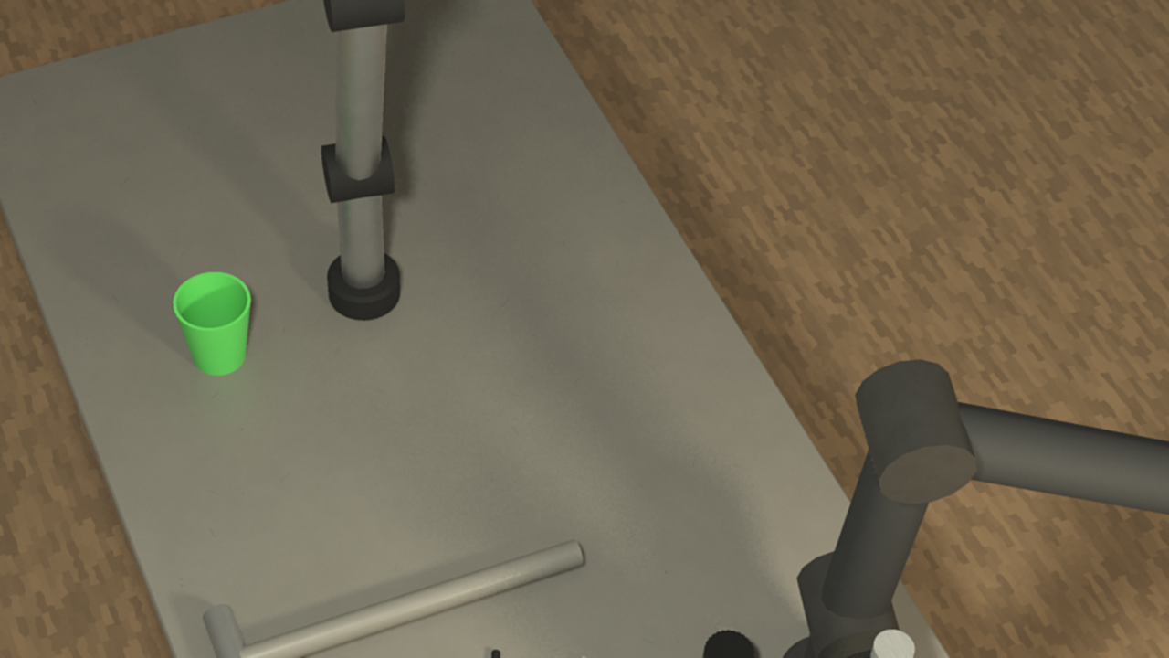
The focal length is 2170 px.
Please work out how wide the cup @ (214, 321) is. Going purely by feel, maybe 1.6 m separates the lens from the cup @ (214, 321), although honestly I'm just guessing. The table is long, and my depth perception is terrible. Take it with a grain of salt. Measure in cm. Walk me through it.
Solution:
Depth ≈ 205.6 cm
Opposite edges: (179, 323), (247, 323)
Size in the image = 247 - 179 = 68 px
True size = depth × size in the image / focal length = 205.6 × 68 / 2170 = 6.4 cm
